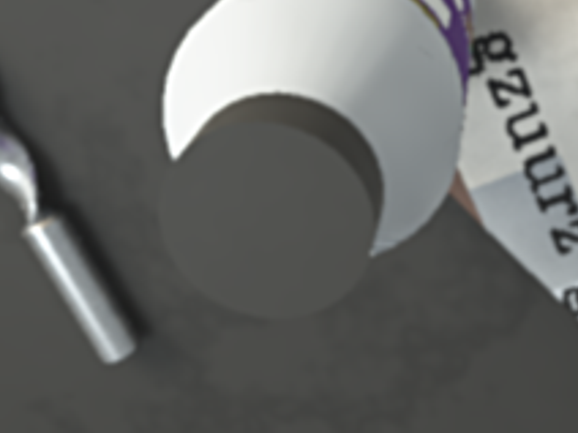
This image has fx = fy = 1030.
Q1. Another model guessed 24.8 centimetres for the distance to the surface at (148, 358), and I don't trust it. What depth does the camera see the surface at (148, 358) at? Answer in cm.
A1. 31.5

